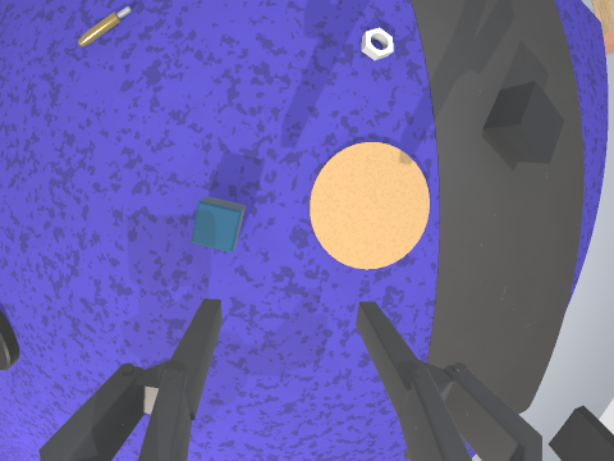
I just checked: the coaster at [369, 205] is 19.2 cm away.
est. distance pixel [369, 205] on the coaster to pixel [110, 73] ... 20.5 cm
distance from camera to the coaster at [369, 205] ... 19.2 cm
